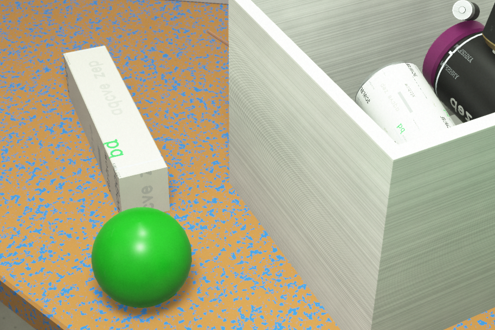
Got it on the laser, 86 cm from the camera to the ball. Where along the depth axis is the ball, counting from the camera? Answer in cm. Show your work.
Distance = 86.0 cm (your figure)
So the depth is 86.0 cm.
